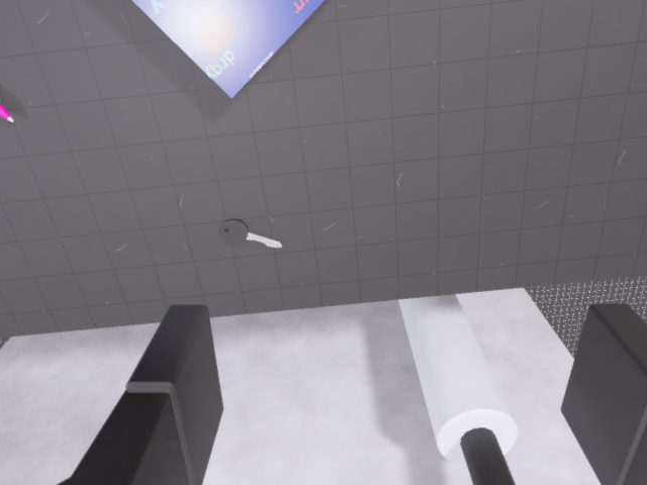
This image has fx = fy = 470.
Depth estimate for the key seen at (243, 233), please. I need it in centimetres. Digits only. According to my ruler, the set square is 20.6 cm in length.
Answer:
42.1
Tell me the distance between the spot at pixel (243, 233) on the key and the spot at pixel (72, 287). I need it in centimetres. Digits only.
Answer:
17.4
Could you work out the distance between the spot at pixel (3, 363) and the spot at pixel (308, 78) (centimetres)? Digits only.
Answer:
84.1
